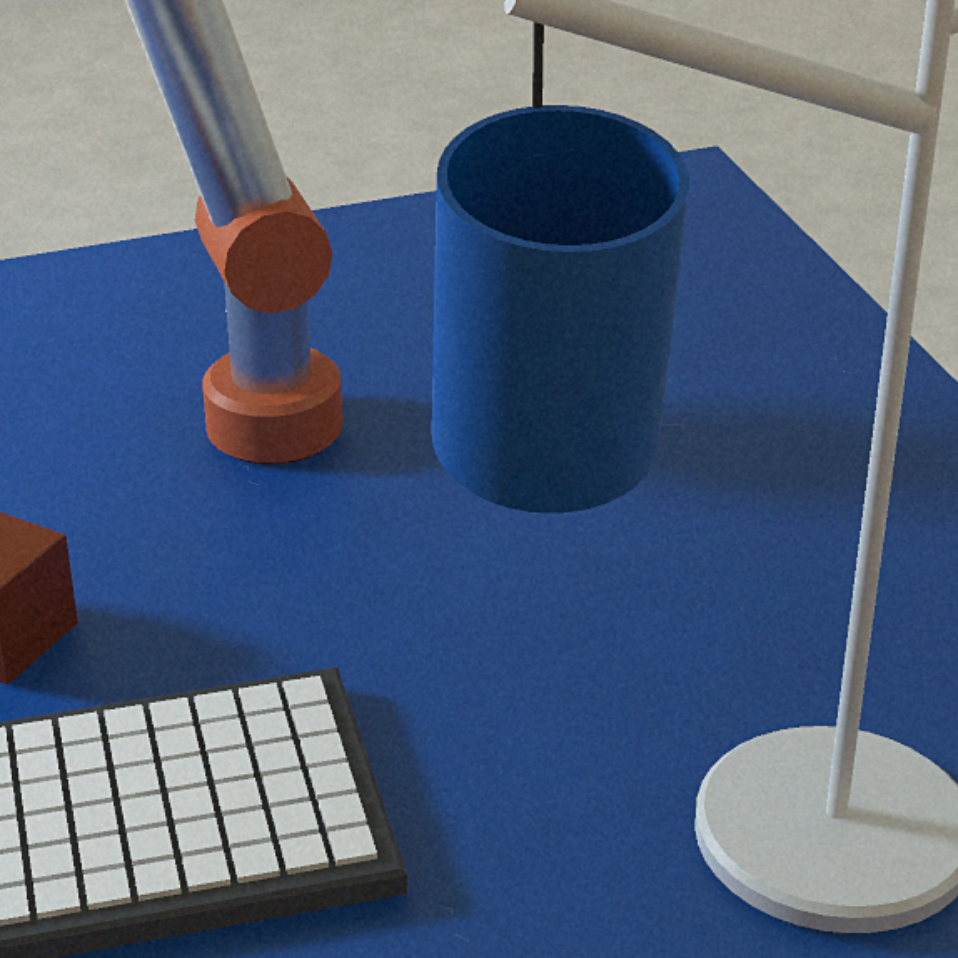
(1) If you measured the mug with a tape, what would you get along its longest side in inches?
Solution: It's about 4.9 inches long.
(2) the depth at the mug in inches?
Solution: 24.5 inches, roughly.
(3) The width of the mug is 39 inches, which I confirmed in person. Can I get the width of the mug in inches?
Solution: 39 inches can't be right. It looks like about 2.8 inches.
